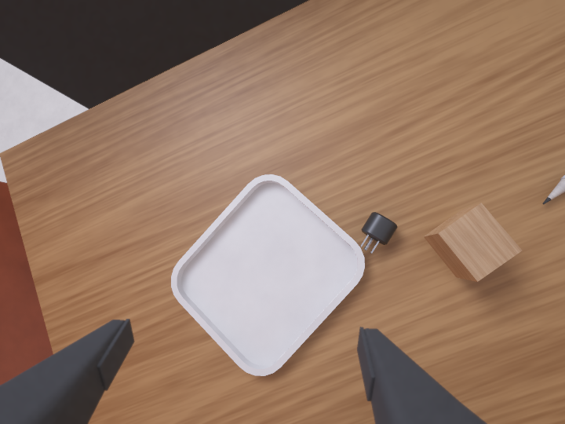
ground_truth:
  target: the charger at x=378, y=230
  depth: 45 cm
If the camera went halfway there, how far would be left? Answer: 22.5 cm.
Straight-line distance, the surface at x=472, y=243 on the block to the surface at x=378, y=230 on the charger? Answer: 10.5 cm.
